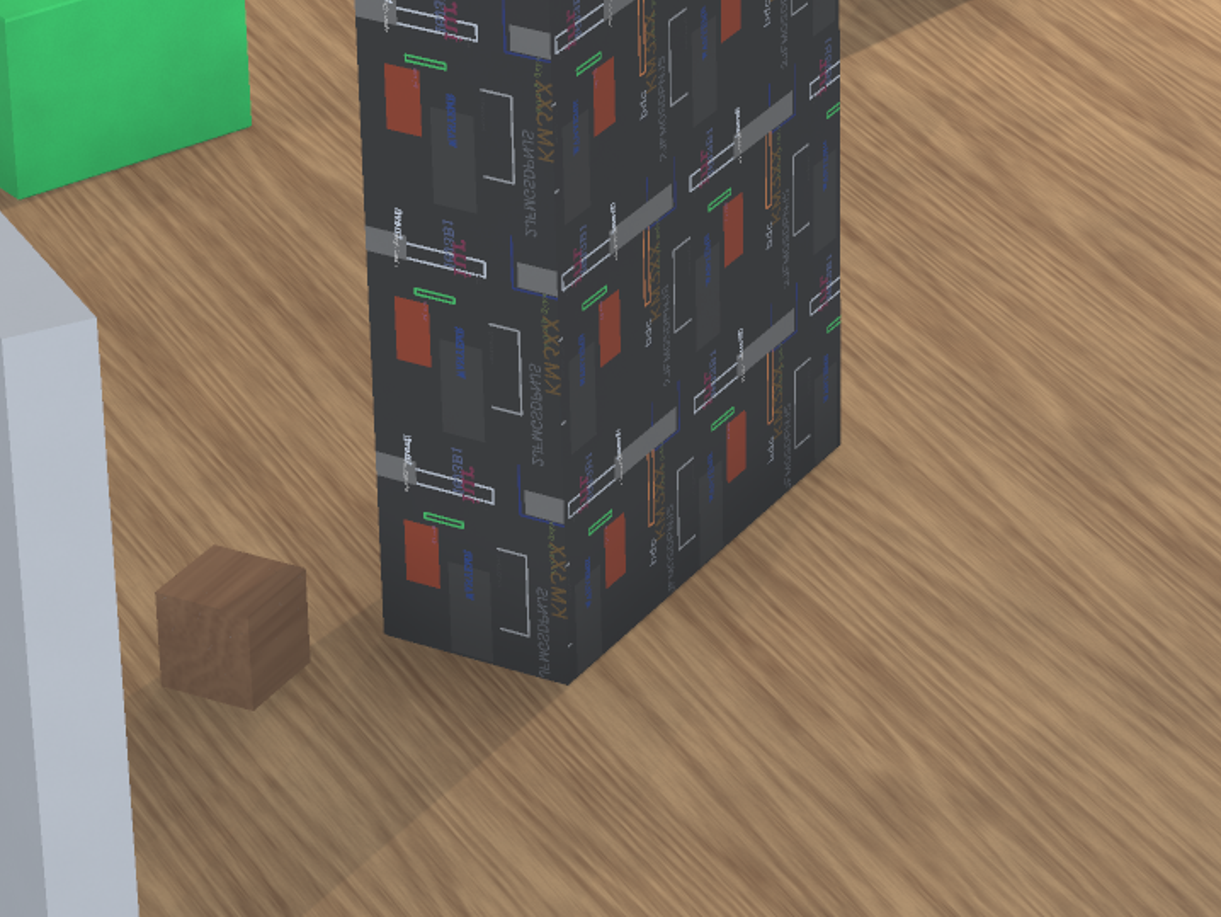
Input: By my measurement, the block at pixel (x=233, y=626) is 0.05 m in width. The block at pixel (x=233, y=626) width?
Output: 0.05 m
